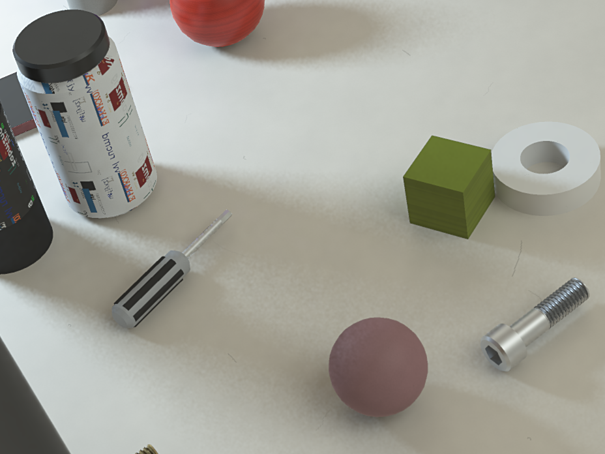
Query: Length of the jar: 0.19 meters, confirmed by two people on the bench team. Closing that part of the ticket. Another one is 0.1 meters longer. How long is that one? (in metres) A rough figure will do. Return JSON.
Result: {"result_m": 0.29}
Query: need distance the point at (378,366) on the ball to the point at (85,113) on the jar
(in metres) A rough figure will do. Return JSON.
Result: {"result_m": 0.35}
